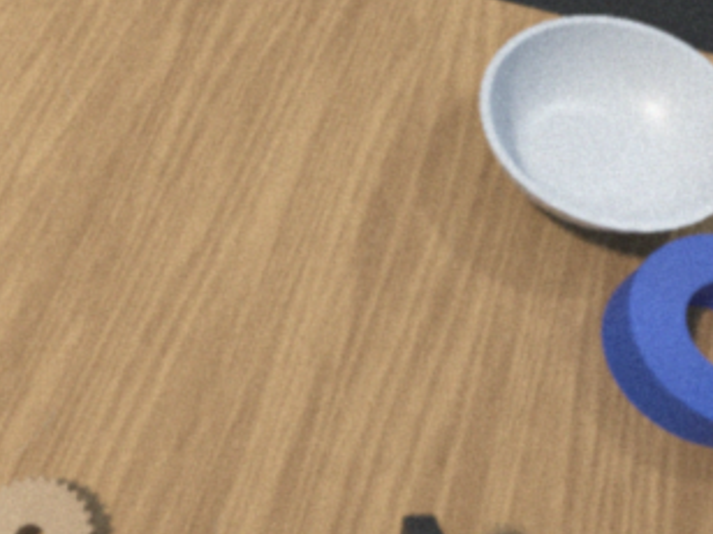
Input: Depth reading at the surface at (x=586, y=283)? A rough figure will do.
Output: 26 cm.
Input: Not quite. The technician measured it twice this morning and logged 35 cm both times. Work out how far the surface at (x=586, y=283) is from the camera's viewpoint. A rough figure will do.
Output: 35 cm.
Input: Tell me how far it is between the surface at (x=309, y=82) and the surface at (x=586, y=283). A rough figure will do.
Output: 17 cm.
